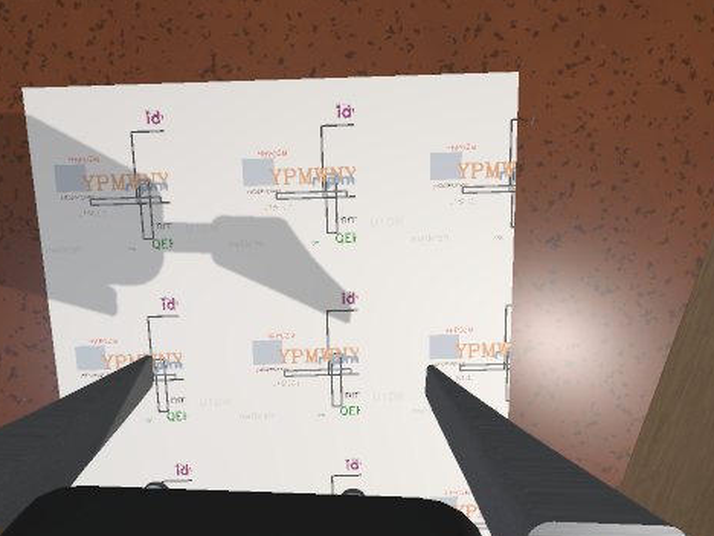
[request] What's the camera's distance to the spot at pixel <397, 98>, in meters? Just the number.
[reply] 0.204
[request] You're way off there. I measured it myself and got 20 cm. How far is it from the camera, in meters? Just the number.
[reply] 0.2
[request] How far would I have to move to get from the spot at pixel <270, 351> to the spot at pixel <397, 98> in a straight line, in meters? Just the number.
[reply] 0.123
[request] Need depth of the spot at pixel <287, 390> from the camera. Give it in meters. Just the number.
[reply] 0.217
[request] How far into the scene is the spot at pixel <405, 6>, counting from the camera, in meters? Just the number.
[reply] 0.195
